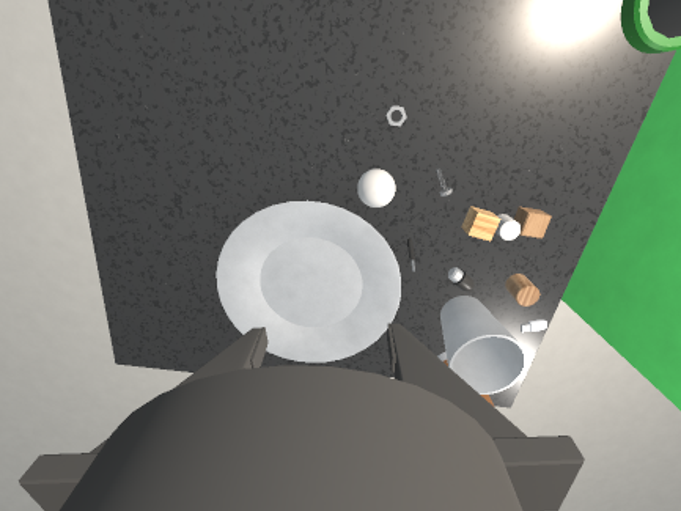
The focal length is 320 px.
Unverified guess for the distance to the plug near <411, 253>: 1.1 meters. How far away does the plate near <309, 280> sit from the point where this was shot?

0.436 meters

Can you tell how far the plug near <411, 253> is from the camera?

0.409 meters

